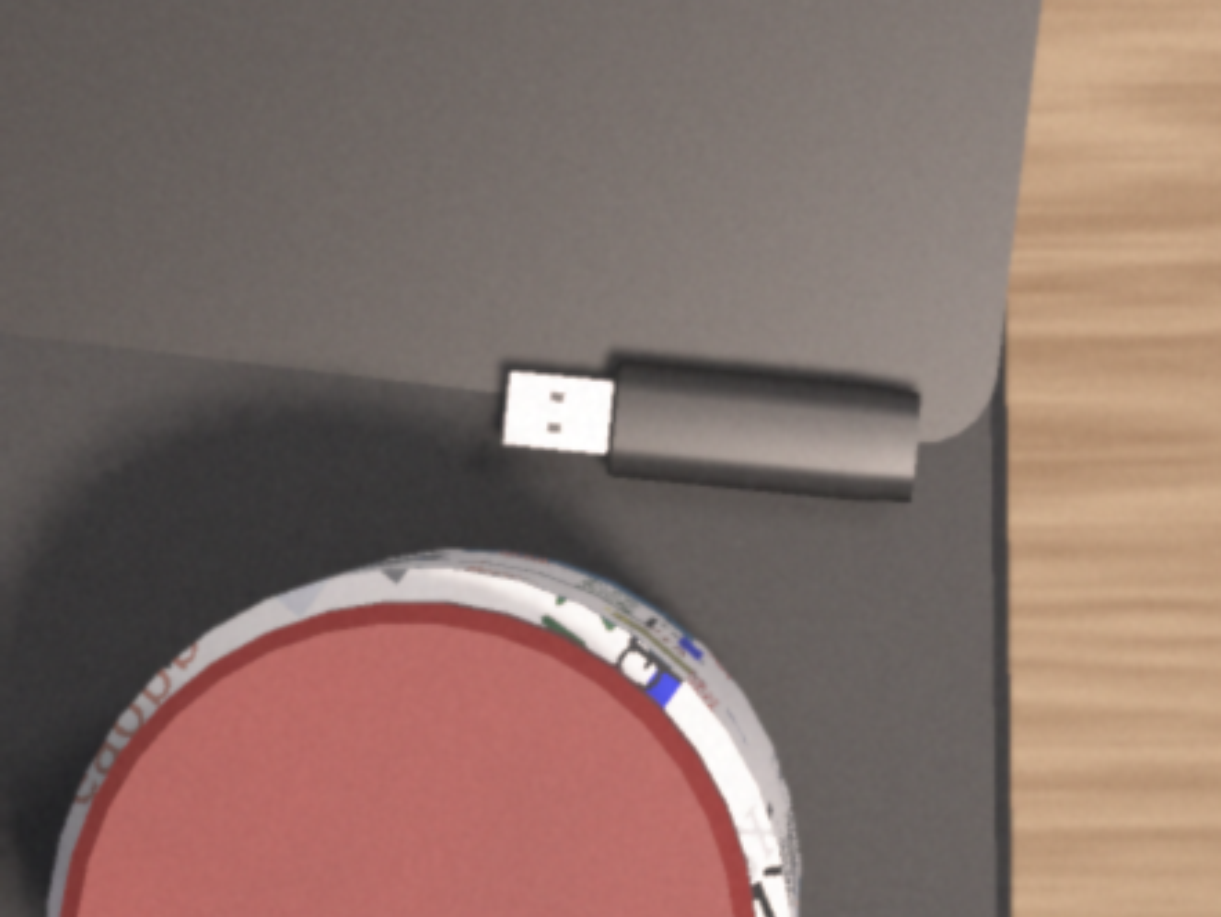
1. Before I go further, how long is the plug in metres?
It's 0.047 meters long.
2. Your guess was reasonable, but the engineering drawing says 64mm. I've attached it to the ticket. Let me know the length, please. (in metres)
0.064 meters, going by the figure you gave.
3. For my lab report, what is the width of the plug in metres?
0.018 meters wide.
